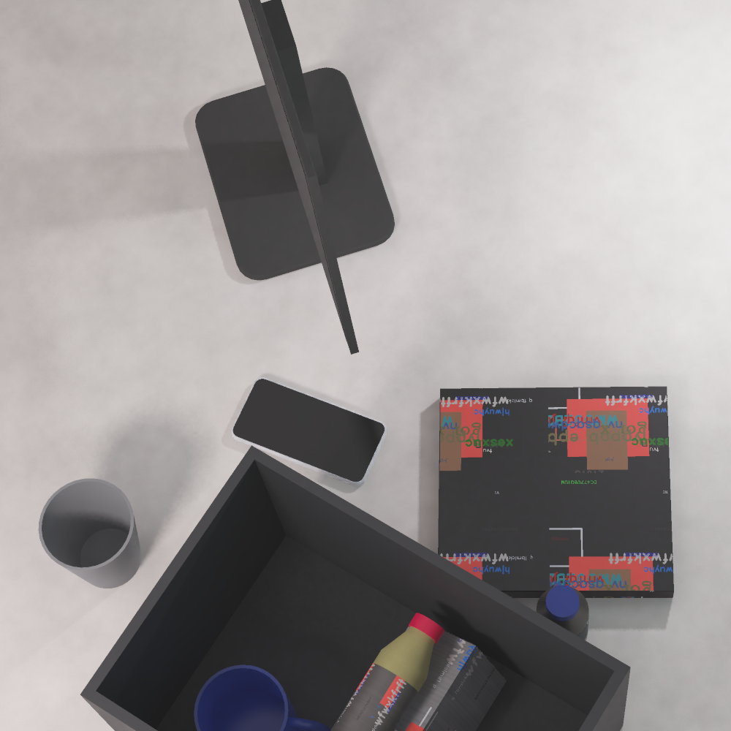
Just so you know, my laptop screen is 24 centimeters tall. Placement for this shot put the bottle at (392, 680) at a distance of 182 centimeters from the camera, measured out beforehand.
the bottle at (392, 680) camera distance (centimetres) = 182
